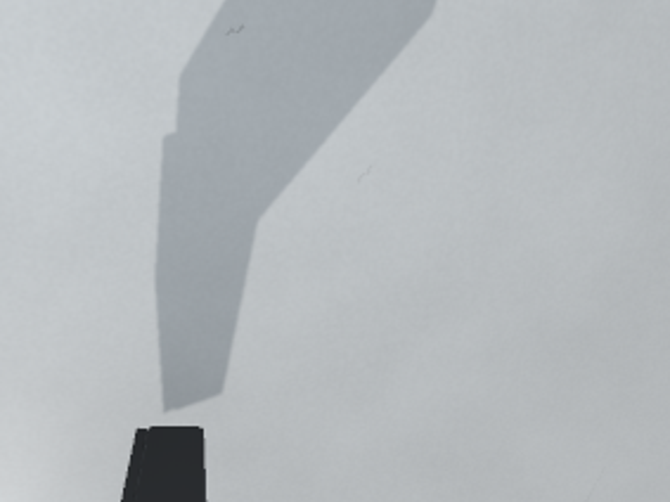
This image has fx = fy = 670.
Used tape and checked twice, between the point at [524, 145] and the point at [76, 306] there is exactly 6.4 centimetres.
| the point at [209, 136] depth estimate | 7.9 centimetres |
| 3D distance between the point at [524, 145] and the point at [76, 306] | 6.4 centimetres |
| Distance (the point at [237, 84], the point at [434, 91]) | 2.6 centimetres |
